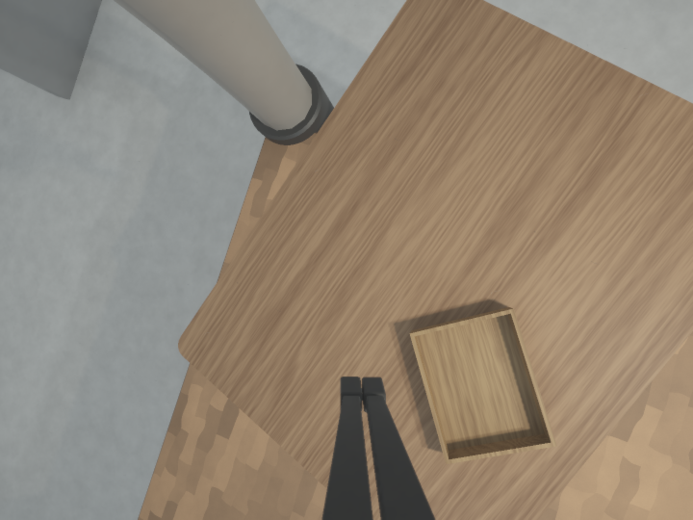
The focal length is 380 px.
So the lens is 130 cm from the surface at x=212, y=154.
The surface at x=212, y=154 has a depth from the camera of 130 cm.
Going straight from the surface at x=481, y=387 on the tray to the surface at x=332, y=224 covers 22.9 cm.
